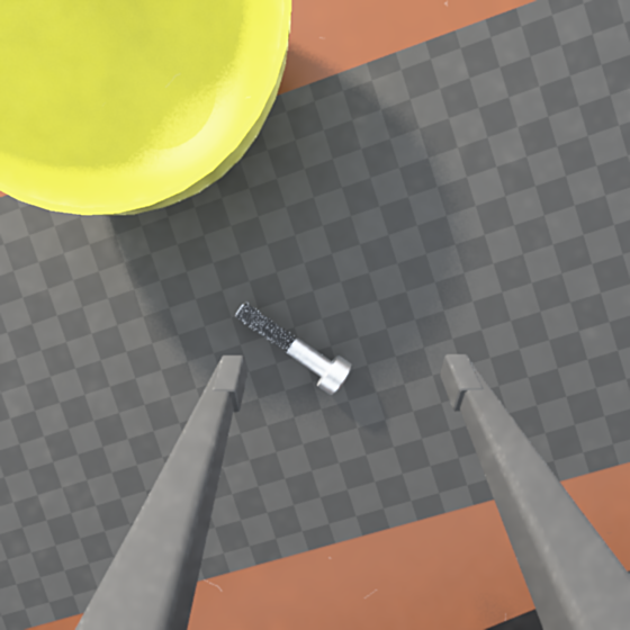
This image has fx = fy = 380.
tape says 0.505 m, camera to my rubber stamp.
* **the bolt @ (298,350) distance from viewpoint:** 0.226 m
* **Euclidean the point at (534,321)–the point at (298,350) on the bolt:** 0.147 m
